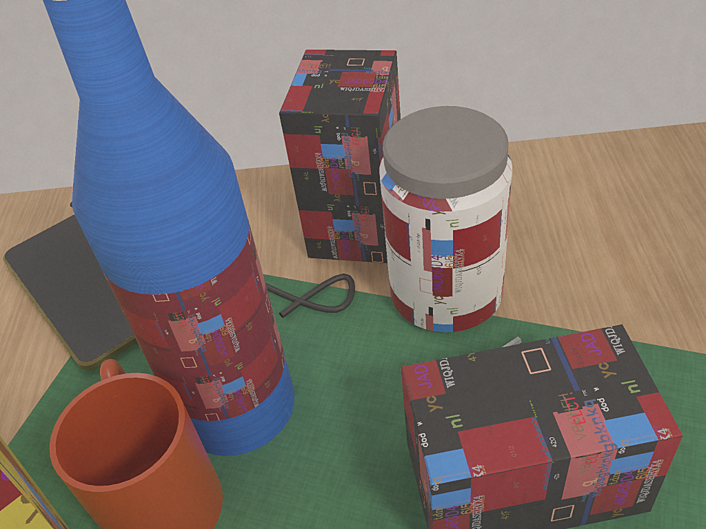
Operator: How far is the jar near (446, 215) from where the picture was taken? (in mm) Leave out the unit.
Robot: 421
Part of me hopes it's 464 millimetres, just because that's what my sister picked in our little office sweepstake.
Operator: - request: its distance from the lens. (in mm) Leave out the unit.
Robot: 421
